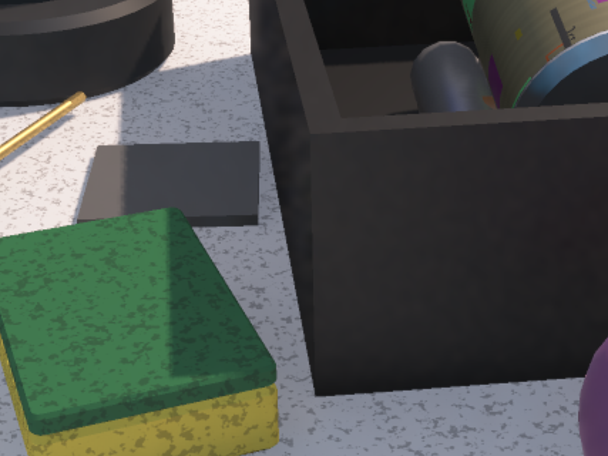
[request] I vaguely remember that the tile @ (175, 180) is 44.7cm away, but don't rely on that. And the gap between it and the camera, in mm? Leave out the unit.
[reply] 457
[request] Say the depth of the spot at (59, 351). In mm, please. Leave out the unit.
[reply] 323
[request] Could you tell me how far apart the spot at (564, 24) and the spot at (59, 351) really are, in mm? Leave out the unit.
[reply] 170
